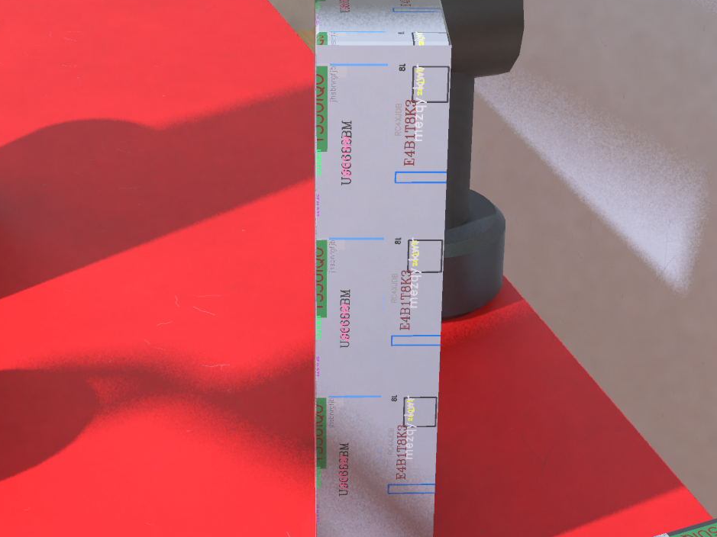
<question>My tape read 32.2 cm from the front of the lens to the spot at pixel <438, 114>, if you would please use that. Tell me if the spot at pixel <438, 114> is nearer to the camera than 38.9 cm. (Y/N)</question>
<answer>Y</answer>
